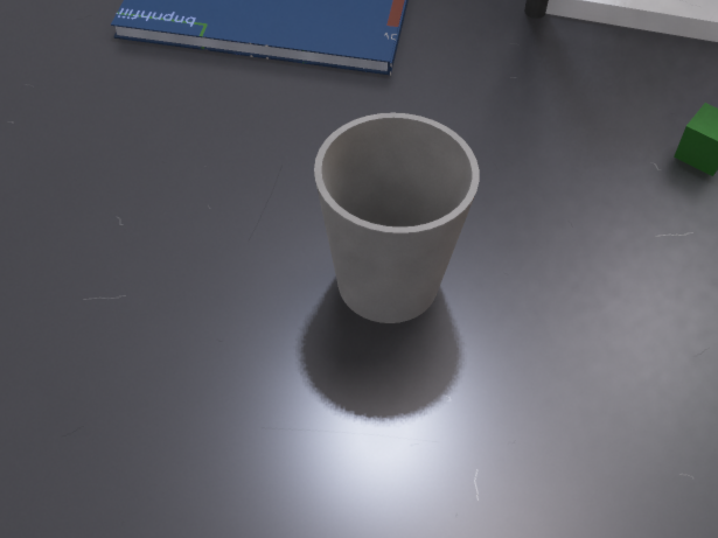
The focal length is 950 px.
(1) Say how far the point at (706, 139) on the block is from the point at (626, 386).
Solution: About 15 cm.
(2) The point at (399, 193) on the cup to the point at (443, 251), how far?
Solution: About 5.4 cm.
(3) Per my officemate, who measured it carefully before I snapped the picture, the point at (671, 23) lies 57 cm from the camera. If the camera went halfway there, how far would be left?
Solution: 28.5 cm.
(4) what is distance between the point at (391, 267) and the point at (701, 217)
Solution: About 18.6 cm.
